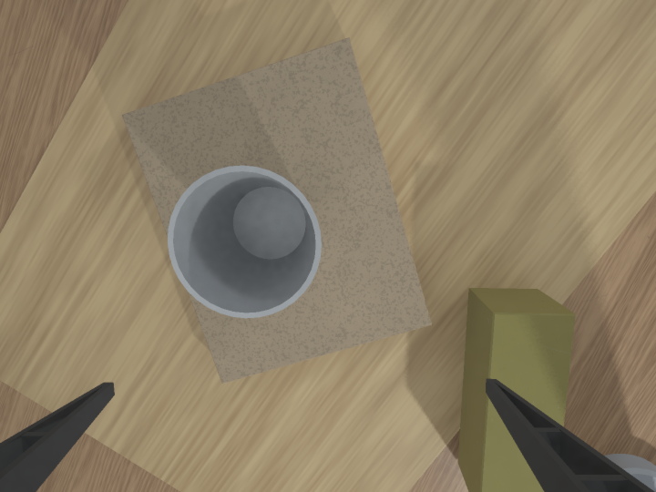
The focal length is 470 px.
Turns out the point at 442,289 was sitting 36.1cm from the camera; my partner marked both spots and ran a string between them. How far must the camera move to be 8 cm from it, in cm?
28.1 cm.
